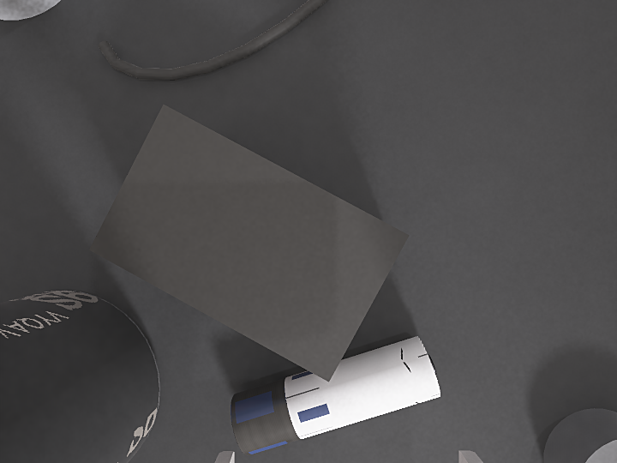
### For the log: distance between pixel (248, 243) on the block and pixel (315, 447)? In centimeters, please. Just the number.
9.3

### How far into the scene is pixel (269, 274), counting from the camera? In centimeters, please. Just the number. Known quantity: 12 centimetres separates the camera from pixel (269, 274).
12

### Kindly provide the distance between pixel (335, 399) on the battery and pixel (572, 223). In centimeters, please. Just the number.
11.2

